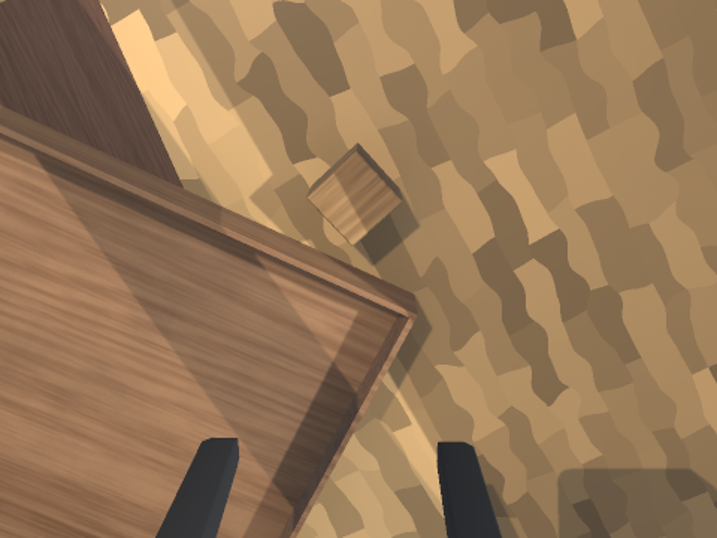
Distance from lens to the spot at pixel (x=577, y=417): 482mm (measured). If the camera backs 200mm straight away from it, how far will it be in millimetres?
It works out to 682mm.
